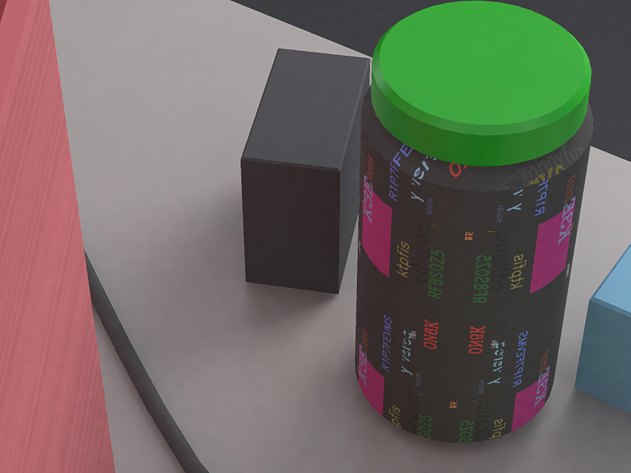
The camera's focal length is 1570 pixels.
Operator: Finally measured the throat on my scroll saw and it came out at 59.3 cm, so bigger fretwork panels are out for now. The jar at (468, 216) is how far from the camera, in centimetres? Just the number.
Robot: 44.8
